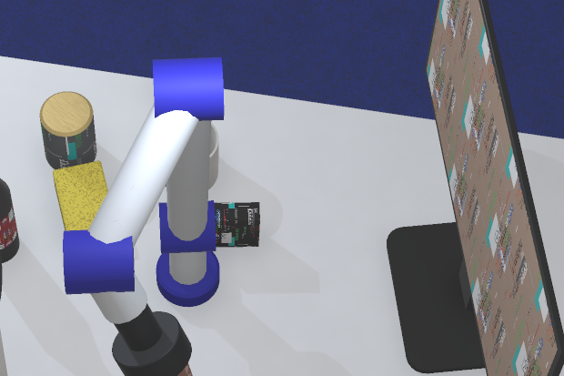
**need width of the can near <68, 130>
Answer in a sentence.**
Width-wise, the can near <68, 130> comes in at 0.07 meters.

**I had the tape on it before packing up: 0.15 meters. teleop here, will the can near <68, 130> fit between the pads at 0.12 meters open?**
No

